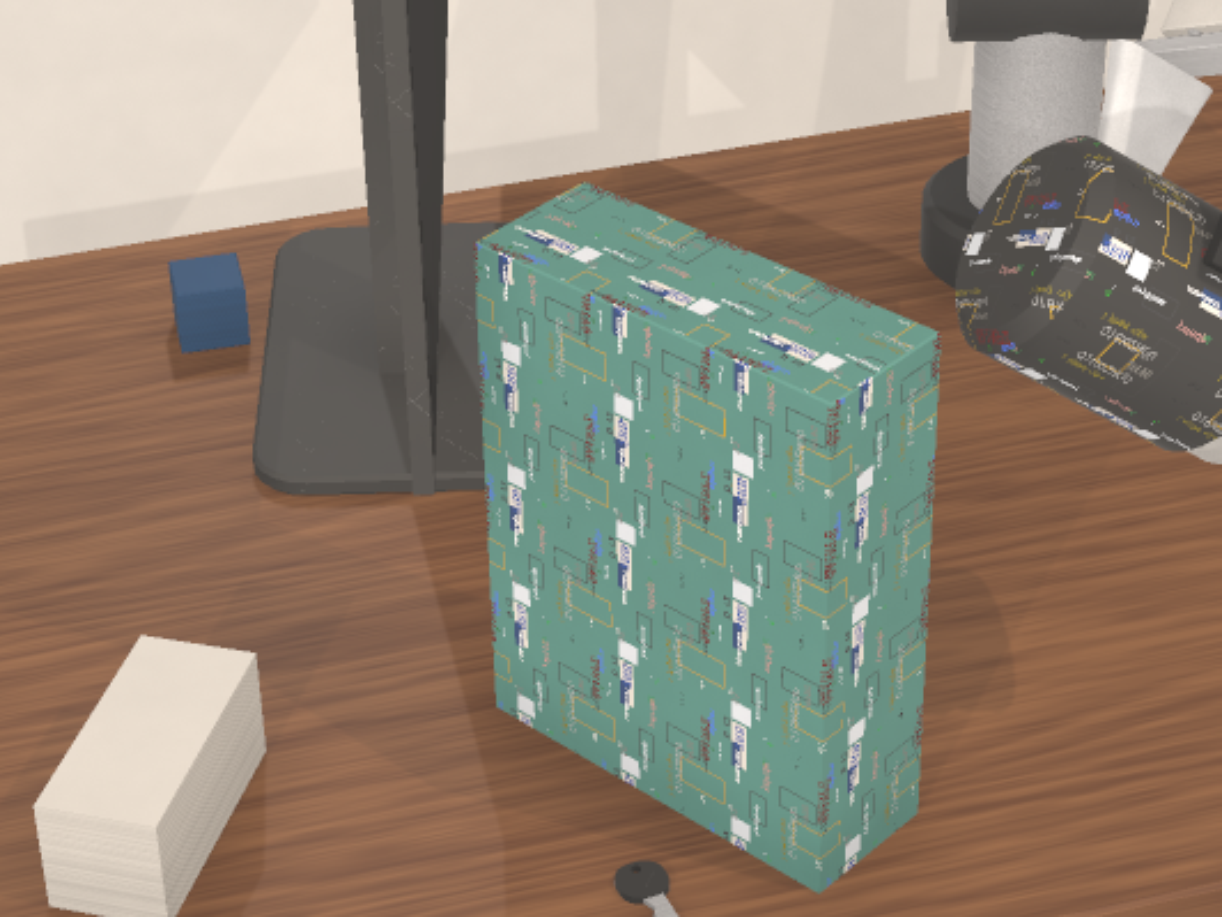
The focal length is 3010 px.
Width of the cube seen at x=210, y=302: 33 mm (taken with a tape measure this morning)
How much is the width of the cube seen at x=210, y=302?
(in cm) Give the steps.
True span ≈ 3.3 cm (as stated)
No estimate is needed, so the answer is 3.3 cm.
